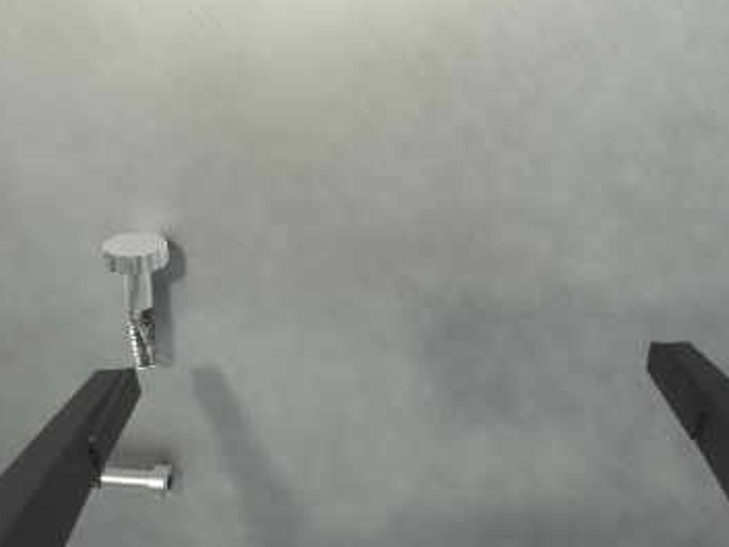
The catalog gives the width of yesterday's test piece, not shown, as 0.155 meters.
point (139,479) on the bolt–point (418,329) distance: 0.092 meters
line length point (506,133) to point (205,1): 0.072 meters
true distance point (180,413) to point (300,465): 0.038 meters
